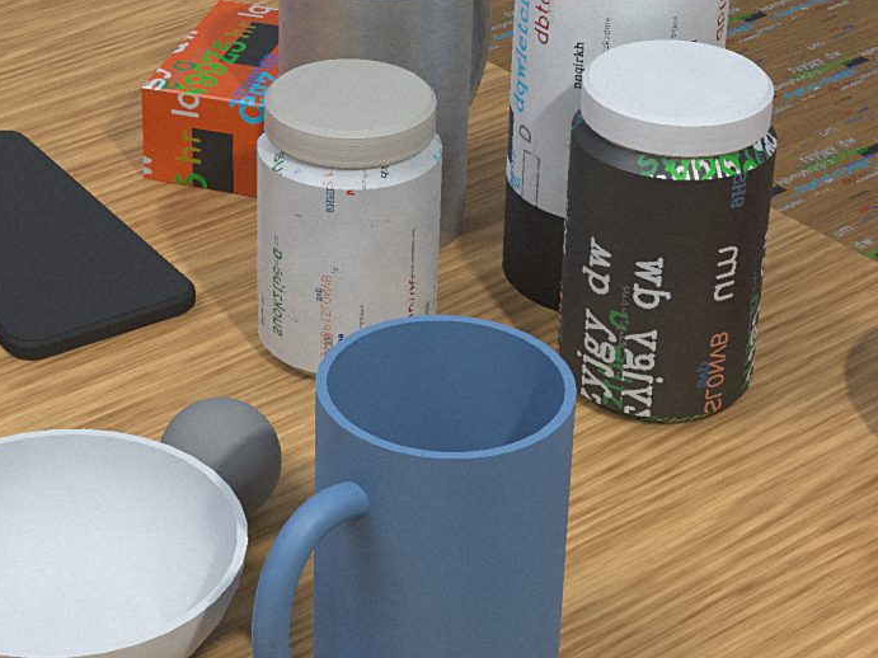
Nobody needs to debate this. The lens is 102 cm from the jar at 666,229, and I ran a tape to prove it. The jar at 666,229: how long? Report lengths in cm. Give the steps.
Distance: about 102.0 cm (given)
Edges: (645, 421), (683, 40)
Span in pixels = sqrt((683 - 645)^2 + (421 - 40)^2) = 383 px
Focal length: about 2400 px
True span = distance * span in pixels / focal length = 102.0 * 383 / 2400 = 16.3 cm
